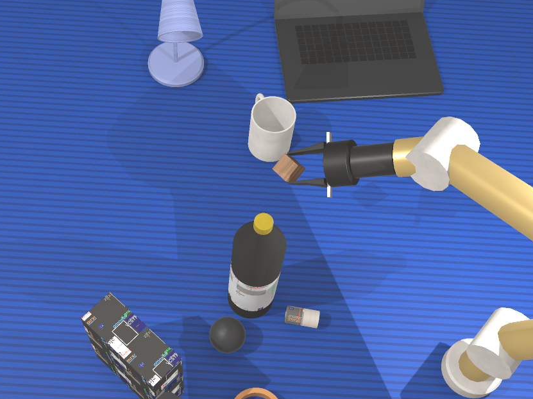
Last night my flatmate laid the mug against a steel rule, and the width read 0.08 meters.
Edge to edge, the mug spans 0.08 meters.
